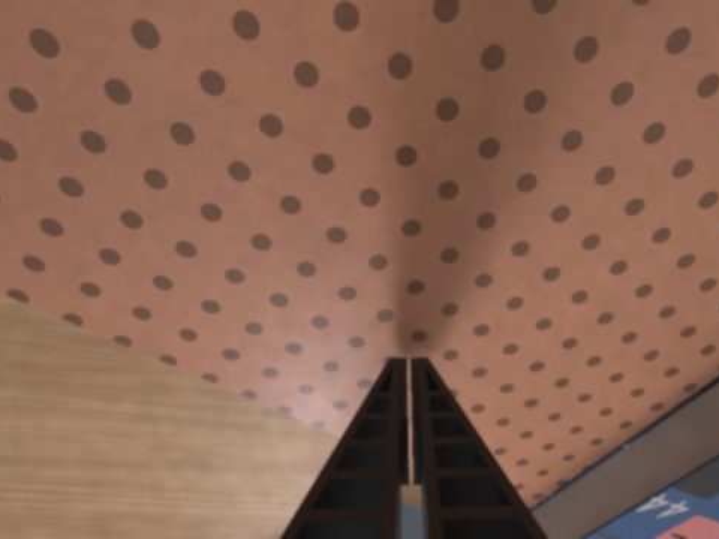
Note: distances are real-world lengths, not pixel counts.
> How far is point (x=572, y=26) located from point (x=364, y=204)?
About 5 centimeters, straight-line.
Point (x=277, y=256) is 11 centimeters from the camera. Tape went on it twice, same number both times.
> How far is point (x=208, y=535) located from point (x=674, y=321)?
Straight line: 19.7 centimeters.
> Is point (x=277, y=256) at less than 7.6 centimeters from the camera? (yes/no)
No.
